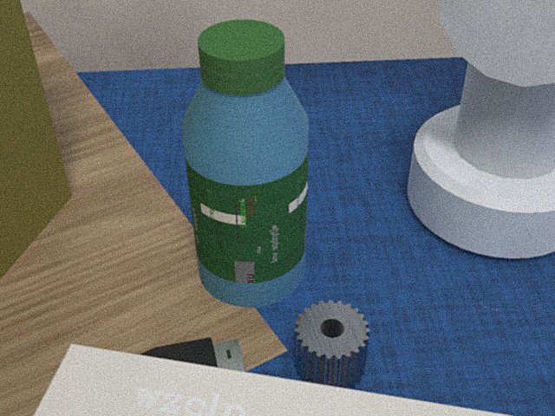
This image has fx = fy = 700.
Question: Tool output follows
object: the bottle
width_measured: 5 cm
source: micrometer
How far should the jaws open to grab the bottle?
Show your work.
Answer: Physical size = 5.0 cm, as given
There's nothing to calculate: the width is 5.0 cm.
